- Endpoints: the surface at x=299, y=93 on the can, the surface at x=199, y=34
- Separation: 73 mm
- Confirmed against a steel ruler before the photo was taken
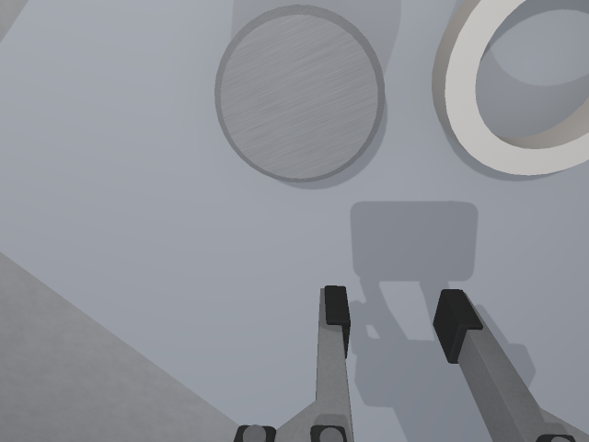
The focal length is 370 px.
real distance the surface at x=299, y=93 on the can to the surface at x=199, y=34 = 73 mm
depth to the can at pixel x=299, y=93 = 183 mm
